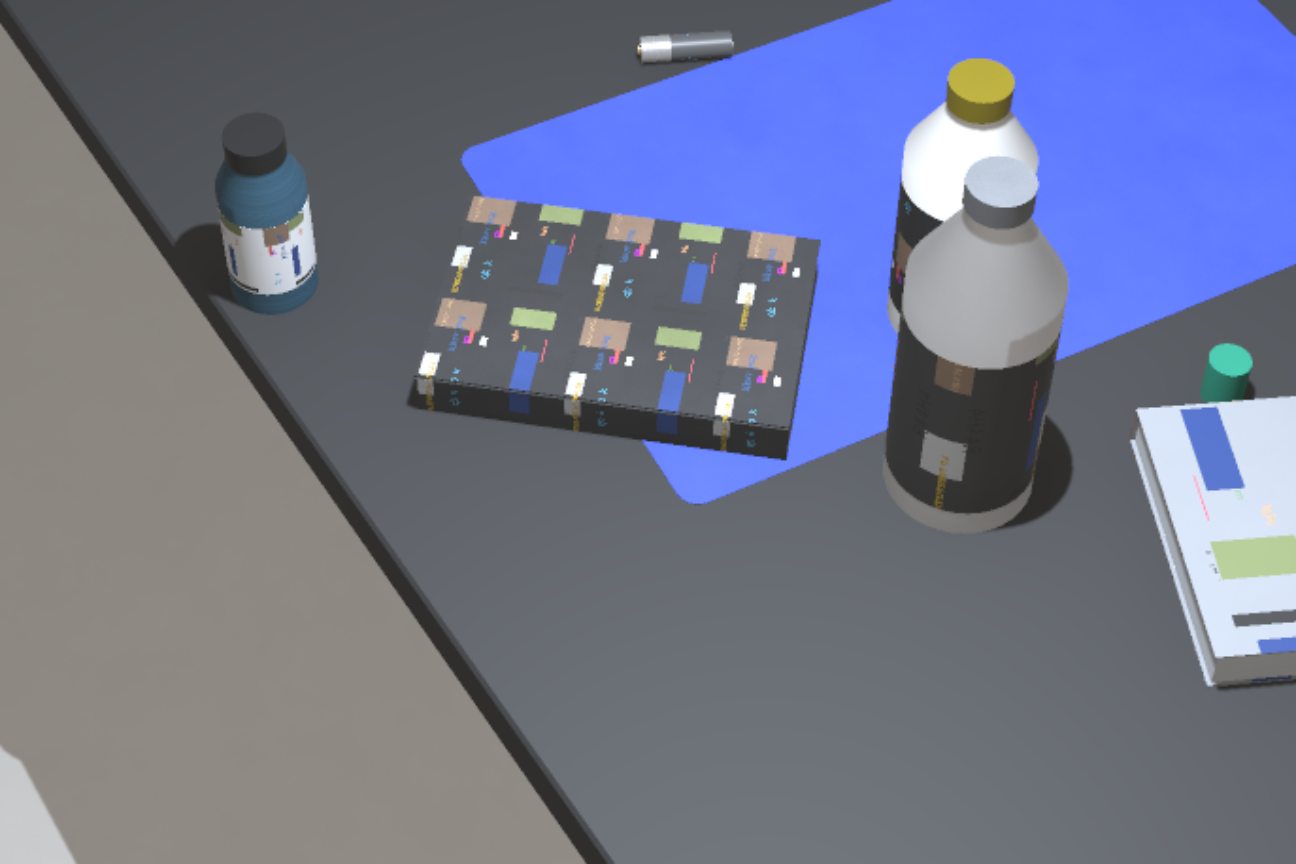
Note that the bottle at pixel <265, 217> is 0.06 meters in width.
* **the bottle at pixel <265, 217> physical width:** 0.06 meters
